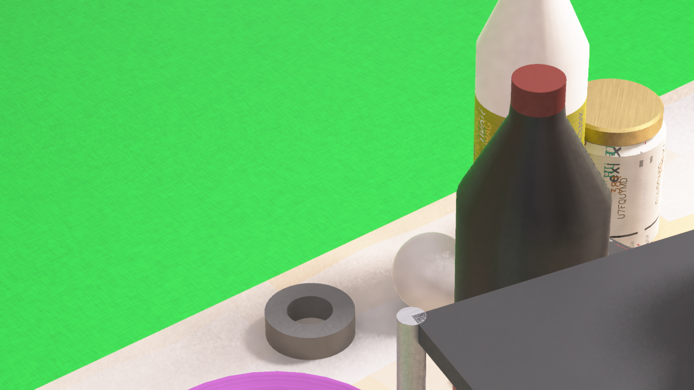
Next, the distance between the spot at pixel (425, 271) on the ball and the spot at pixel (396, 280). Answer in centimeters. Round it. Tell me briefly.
Straight line: 3 cm.
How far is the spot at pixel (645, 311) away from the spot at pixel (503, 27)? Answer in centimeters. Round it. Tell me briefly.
Close to 35 cm.
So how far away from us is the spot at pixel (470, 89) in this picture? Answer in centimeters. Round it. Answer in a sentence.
The camera is 337 cm from the spot at pixel (470, 89).
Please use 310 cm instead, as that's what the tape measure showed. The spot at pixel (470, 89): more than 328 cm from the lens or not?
no
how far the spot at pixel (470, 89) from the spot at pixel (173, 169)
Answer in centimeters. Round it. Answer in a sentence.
I get 46 cm.
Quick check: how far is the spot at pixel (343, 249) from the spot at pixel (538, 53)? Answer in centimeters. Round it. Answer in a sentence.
It comes to 23 cm.
